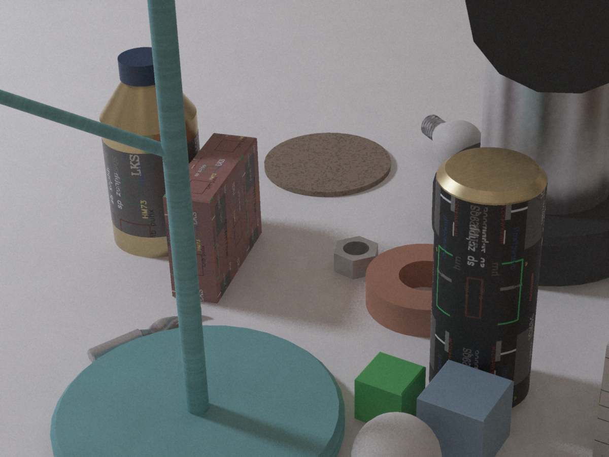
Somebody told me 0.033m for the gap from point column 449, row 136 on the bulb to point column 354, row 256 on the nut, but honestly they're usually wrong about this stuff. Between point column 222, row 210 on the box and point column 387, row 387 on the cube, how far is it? Straight line: 0.163m.
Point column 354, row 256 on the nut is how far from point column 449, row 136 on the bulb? Roughly 0.145m in a straight line.
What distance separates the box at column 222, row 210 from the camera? Approximately 0.708m.
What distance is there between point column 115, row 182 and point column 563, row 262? Just about 0.278m.
